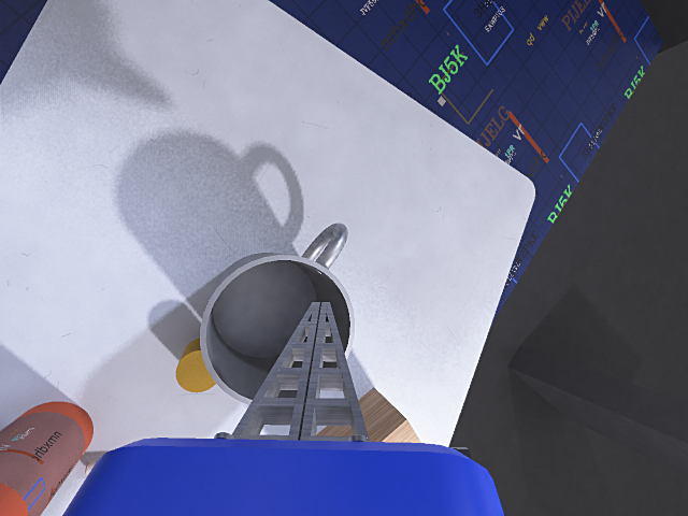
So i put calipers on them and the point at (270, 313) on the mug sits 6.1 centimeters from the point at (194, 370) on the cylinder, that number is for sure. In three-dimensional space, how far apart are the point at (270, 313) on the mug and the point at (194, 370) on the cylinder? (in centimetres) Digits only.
6.1

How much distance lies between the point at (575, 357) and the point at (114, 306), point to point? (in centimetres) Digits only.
171.3

